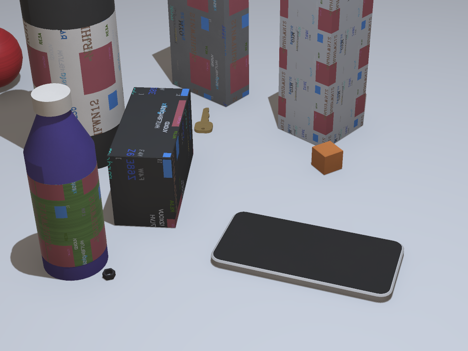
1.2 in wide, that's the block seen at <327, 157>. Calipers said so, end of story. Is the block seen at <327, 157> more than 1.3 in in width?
No
